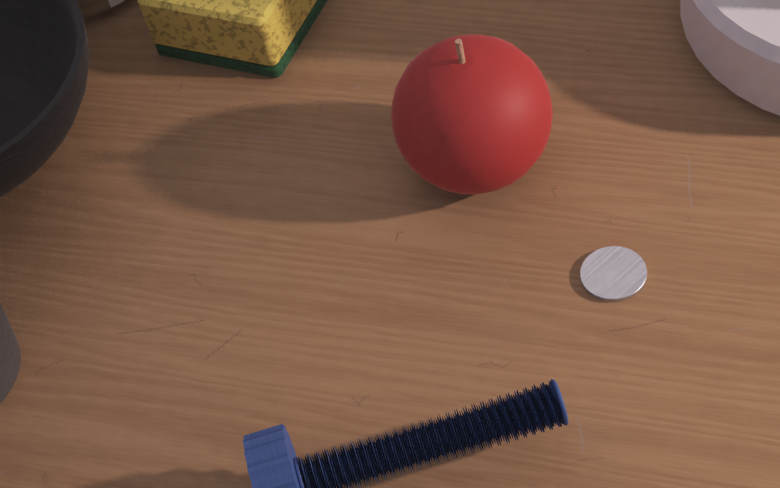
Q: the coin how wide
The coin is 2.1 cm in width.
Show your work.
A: Actual size = 2.1 cm (from the question)
There's nothing to calculate: the width is 2.1 cm.
